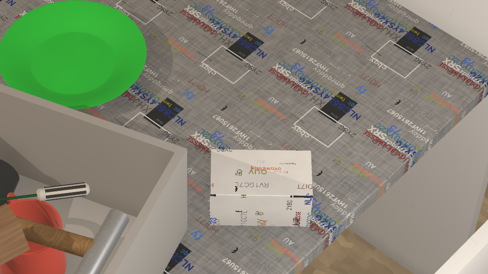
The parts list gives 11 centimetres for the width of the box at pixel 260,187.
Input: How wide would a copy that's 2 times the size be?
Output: 22 centimetres.
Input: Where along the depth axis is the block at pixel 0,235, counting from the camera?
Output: 144 centimetres.
